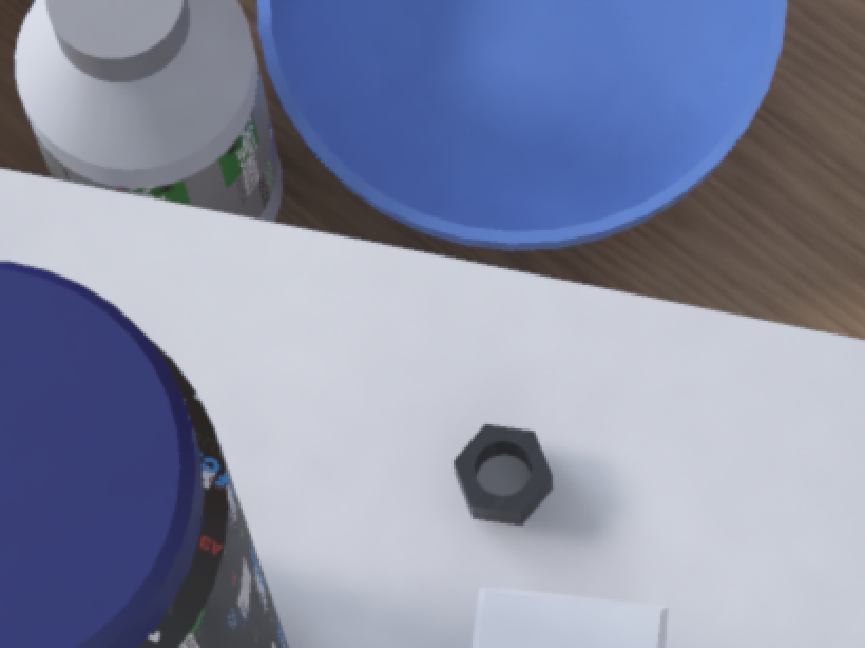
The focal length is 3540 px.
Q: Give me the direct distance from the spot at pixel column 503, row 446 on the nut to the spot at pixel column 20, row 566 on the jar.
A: Around 6.8 in.
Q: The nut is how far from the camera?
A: Around 25.7 in.
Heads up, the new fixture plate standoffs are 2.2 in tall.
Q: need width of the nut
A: Around 0.6 in.
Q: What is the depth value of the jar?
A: Around 19.4 in.
